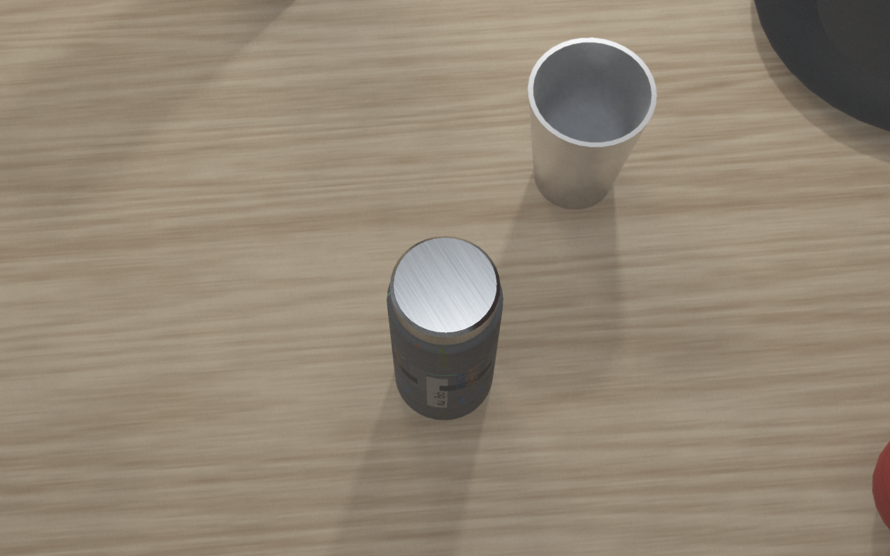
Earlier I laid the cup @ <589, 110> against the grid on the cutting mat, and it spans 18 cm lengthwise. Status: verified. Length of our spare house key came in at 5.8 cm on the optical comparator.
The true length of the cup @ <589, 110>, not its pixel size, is 18 cm.
